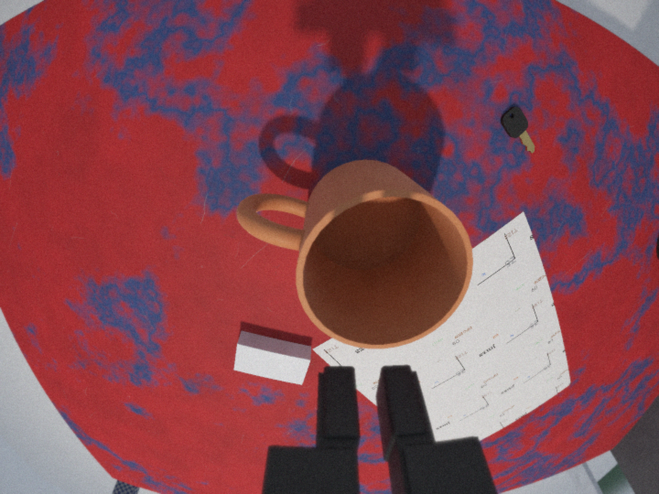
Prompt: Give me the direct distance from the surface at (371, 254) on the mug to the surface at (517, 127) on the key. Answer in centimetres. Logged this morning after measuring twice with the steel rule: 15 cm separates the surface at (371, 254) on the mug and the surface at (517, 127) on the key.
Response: 15

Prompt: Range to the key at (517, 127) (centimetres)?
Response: 19.4

